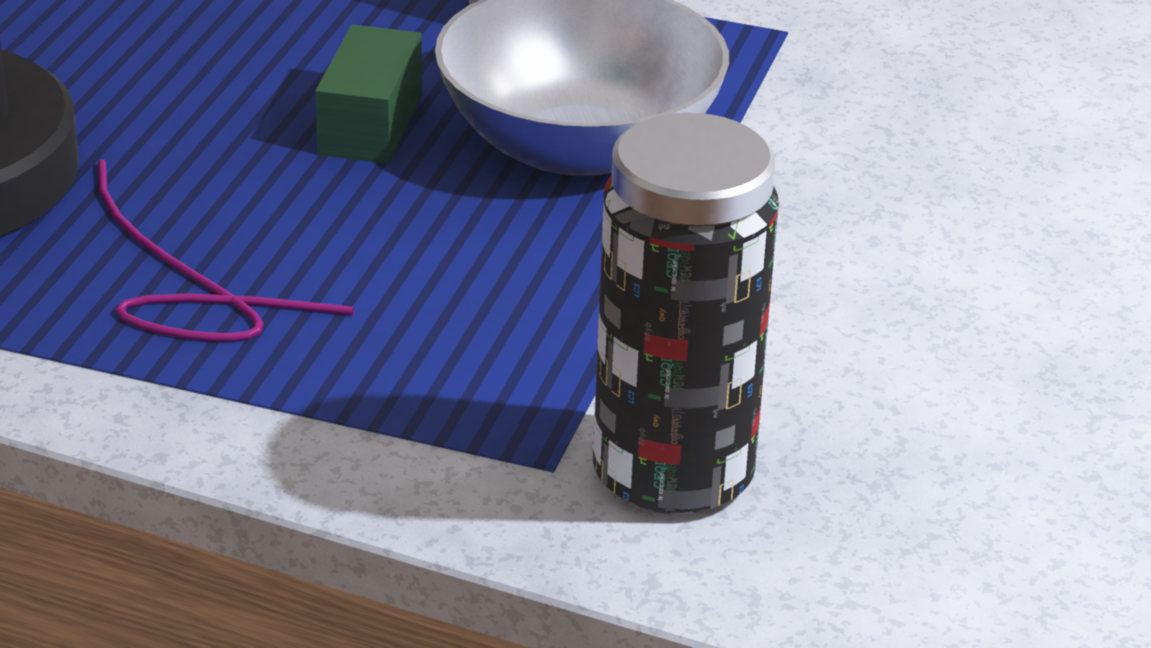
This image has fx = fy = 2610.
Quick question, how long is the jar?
16 centimeters
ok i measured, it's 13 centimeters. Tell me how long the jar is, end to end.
13 centimeters
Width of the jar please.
5.3 centimeters
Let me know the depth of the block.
100.7 centimeters
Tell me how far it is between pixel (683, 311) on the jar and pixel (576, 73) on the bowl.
28.4 centimeters
